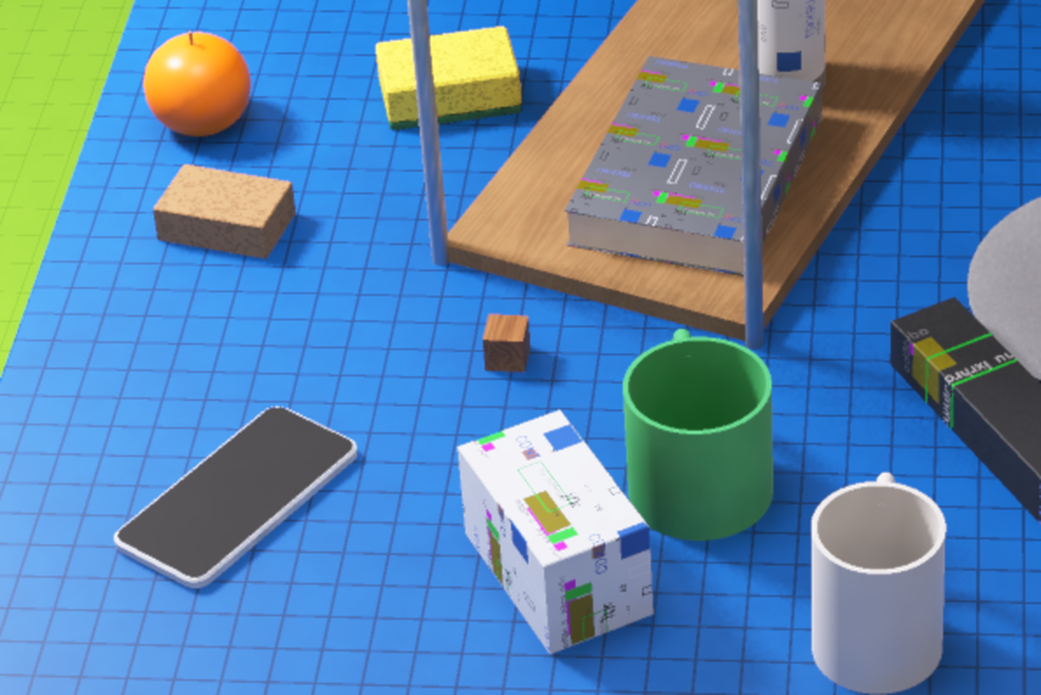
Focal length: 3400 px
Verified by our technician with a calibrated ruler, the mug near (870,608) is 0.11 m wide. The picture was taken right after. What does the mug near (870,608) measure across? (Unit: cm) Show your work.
True size = 11.0 cm (as stated)
Answer: 11.0 cm
